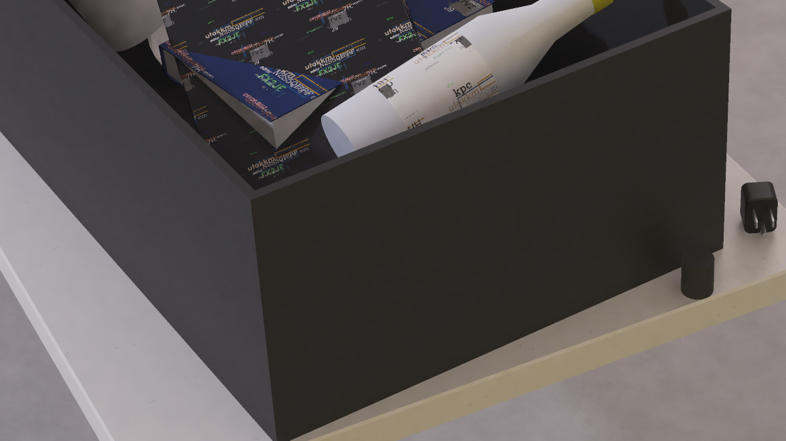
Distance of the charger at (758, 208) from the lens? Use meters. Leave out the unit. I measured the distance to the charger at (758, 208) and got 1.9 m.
1.9
